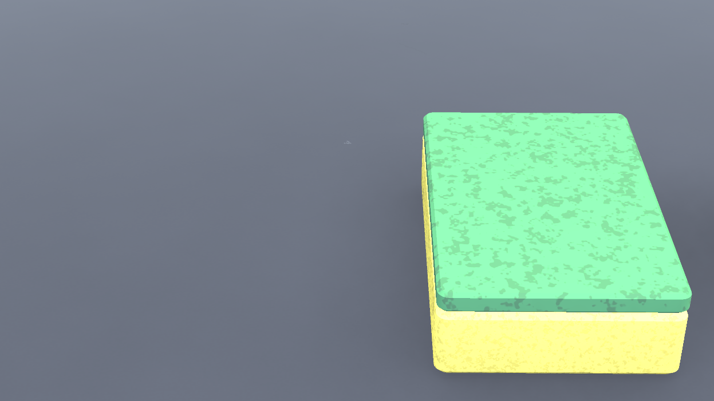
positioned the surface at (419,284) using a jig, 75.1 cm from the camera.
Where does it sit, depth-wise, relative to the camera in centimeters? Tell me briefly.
The distance between the lens and the surface at (419,284) is 75.1 cm.
